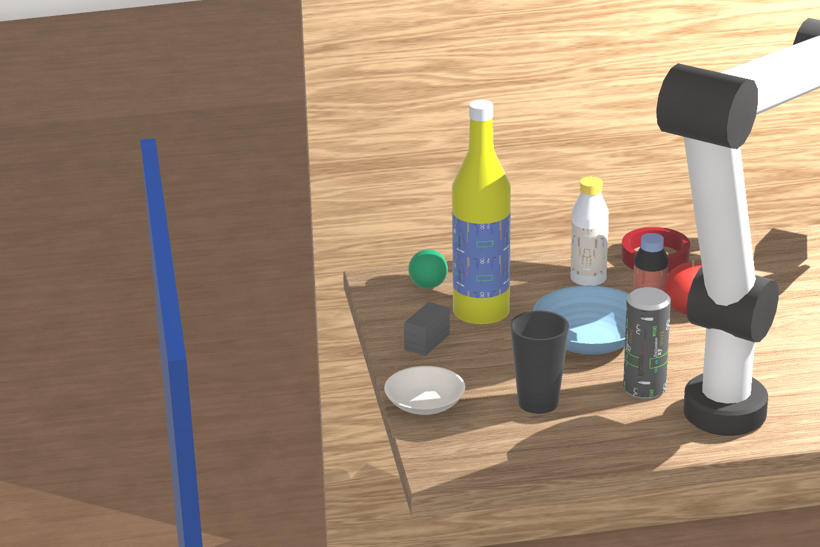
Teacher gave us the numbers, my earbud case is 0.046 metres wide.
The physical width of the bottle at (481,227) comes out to 0.07 metres.
